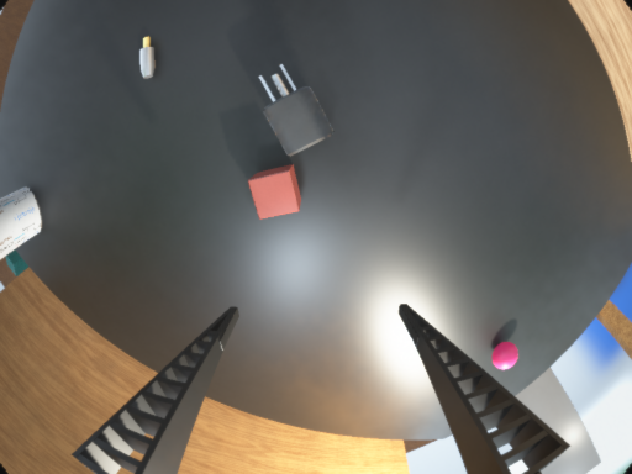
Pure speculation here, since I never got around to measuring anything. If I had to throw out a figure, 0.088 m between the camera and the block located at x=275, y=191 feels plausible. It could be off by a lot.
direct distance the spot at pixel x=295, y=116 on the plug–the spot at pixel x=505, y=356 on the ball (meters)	0.353
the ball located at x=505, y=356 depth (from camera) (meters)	0.219
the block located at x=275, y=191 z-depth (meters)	0.136
